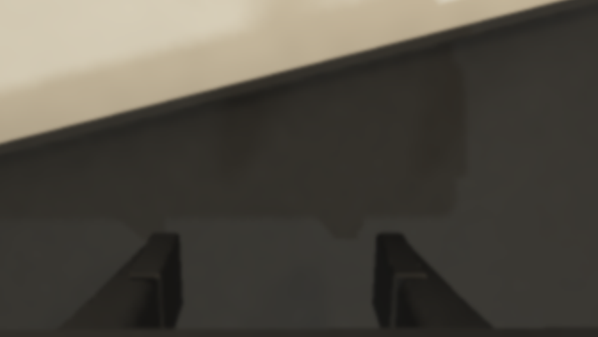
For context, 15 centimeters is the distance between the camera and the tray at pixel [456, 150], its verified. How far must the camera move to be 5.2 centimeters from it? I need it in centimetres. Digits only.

9.8

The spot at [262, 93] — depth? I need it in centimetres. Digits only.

14.7

